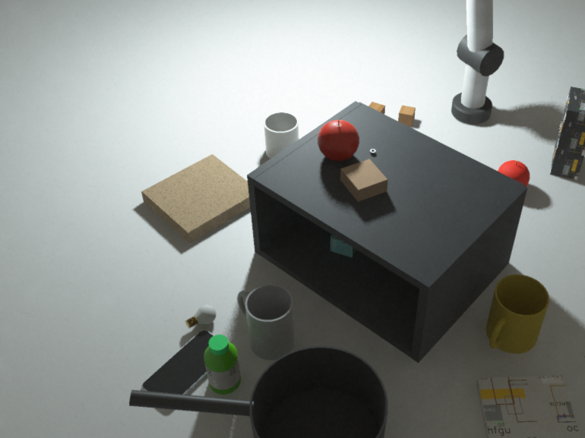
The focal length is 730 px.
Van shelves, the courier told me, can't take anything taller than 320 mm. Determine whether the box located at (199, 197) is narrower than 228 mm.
yes
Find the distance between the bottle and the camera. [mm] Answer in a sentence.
Seen from the camera, the bottle lies at a depth of 1136 mm.
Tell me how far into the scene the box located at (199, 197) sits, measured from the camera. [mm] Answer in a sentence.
Along the camera's viewing axis, the box located at (199, 197) is 1486 mm out.
